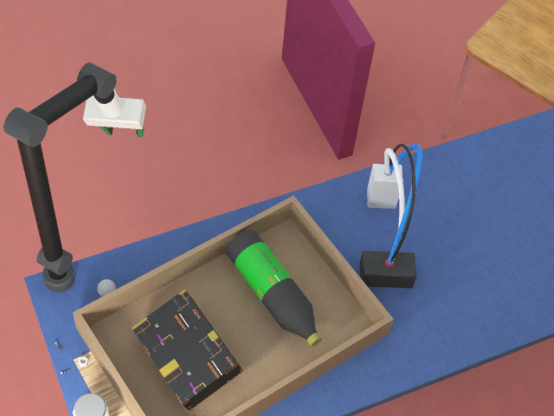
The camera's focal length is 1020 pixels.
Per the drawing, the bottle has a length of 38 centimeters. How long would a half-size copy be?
19 centimeters.
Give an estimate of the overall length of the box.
27 centimeters.
